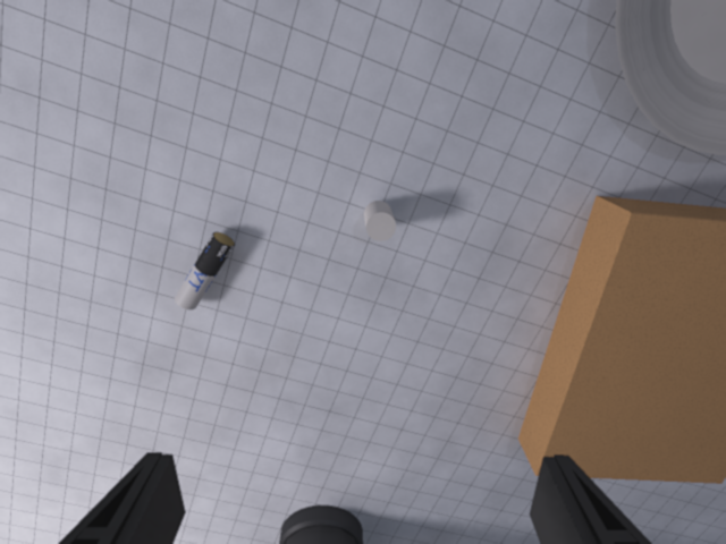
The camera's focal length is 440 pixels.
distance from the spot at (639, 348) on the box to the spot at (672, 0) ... 242 millimetres.
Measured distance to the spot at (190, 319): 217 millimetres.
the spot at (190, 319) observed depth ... 217 millimetres.
